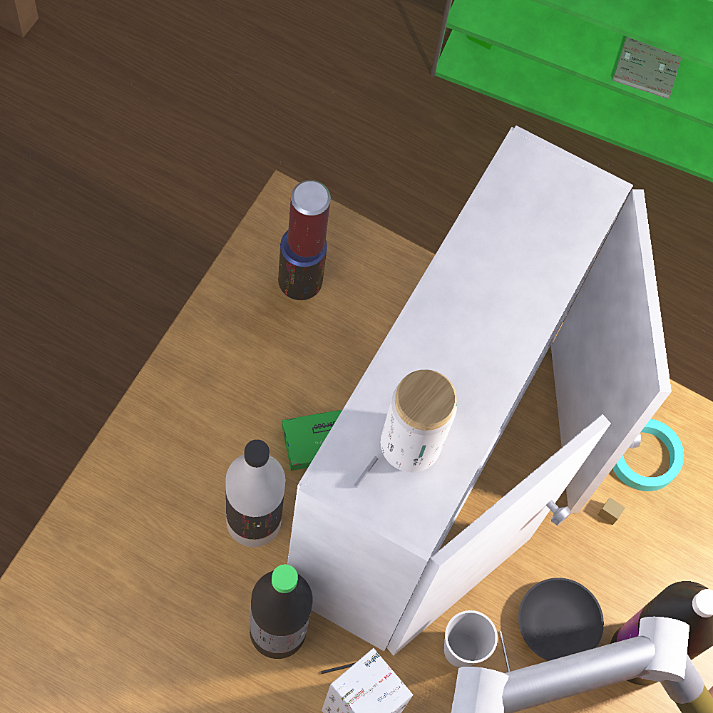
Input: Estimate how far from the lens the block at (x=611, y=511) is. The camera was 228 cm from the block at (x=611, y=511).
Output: 228 cm
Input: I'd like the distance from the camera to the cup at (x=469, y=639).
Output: 222 cm
